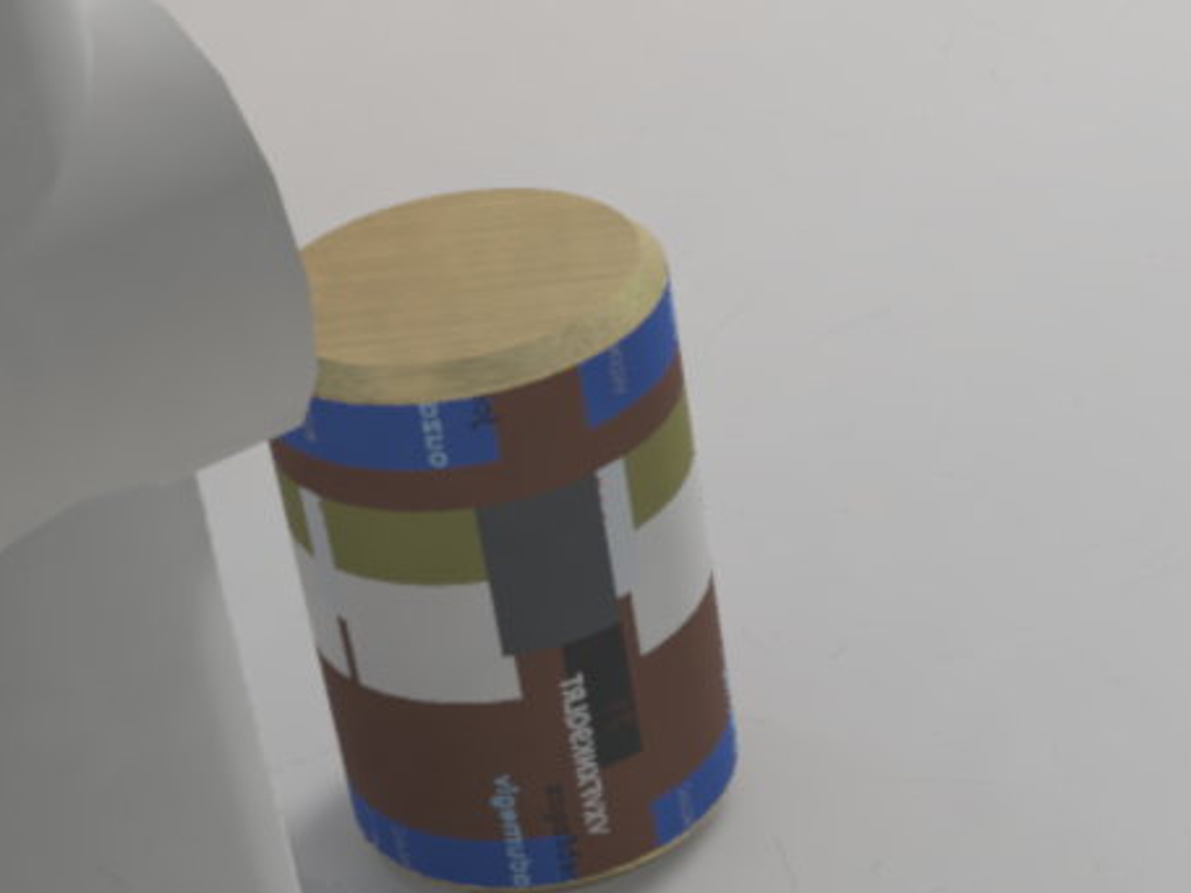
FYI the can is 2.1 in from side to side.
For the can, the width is 2.1 in.
